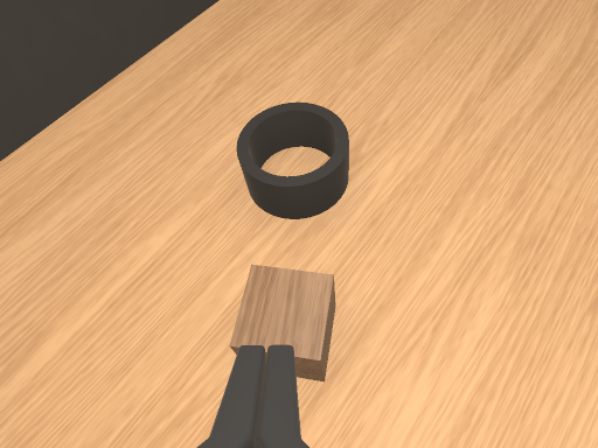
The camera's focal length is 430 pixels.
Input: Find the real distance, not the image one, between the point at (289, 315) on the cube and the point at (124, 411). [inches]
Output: Roughly 6 inches
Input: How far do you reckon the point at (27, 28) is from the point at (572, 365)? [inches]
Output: Roughly 30 inches
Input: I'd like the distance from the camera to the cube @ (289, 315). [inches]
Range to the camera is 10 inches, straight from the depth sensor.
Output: 10 inches
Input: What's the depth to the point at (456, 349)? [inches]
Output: Roughly 11 inches
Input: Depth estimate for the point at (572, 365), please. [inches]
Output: Roughly 11 inches
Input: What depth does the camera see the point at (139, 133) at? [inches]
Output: Roughly 17 inches
